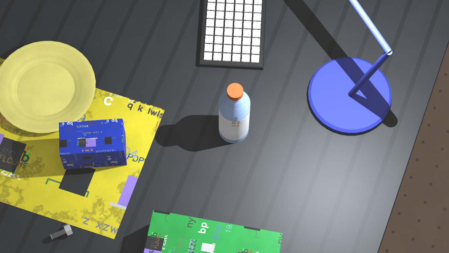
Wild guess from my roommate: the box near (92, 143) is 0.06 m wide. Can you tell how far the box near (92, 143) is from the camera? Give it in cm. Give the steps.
Actual size: about 12.5 cm
Endpoints: (59, 146), (125, 141)
Size in the image = sqrt((125 - 59)^2 + (146 - 141)^2) = 66 px
Focal length: about 1150 px
Depth = focal length * actual size / size in the image = 1150 * 12.5 / 66 = 217.8 cm
